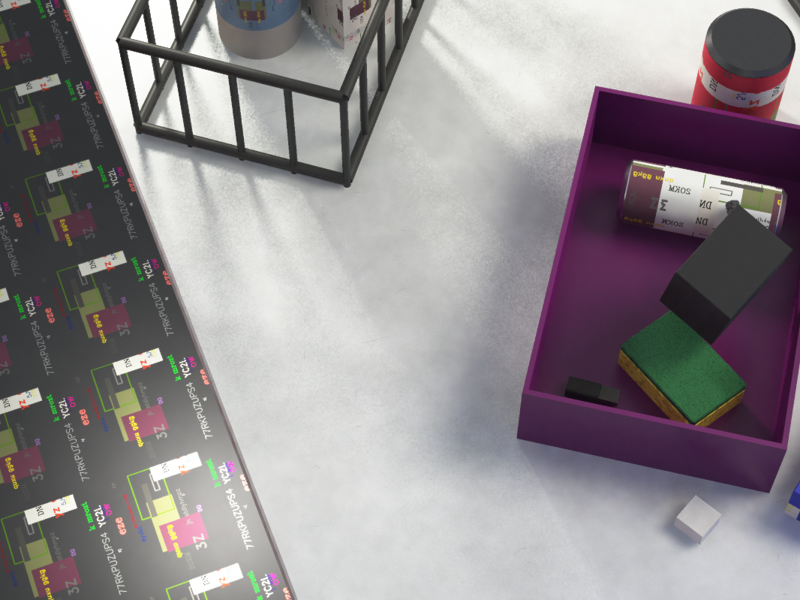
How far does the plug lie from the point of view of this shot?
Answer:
1.43 m
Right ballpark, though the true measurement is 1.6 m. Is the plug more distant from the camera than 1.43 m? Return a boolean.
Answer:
True
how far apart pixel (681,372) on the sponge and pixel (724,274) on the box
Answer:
0.12 m
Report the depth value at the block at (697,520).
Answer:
1.54 m
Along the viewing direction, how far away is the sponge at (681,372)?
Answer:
1.59 m
